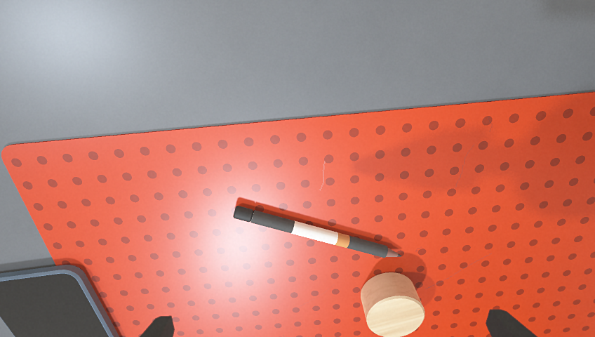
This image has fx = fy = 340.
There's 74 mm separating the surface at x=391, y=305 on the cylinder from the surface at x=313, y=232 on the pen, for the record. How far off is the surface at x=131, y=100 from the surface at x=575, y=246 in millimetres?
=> 313 mm
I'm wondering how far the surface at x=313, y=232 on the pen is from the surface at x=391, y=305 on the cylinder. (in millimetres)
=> 74 mm
